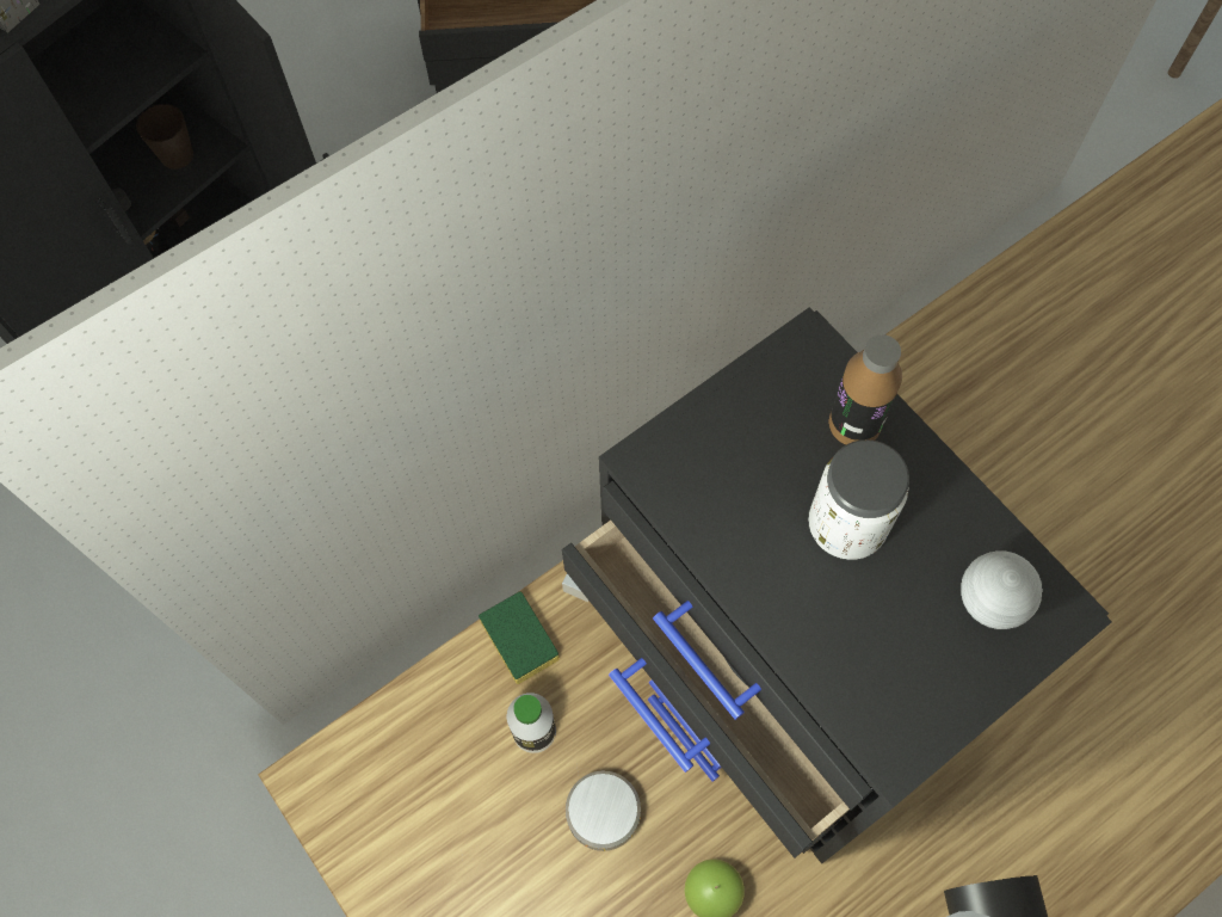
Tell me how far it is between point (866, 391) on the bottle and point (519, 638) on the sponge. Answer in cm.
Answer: 60.7
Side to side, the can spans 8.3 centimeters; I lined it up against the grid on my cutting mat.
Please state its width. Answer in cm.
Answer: 8.3
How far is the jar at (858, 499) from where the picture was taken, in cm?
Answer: 105.5
